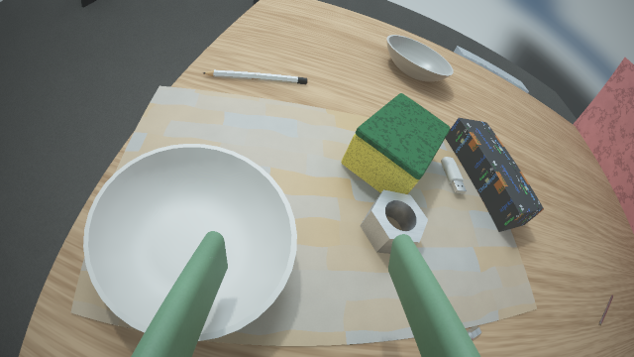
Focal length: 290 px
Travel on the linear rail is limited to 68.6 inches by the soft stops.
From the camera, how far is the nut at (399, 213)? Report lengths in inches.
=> ~8.1 inches
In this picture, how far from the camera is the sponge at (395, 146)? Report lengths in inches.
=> ~8 inches
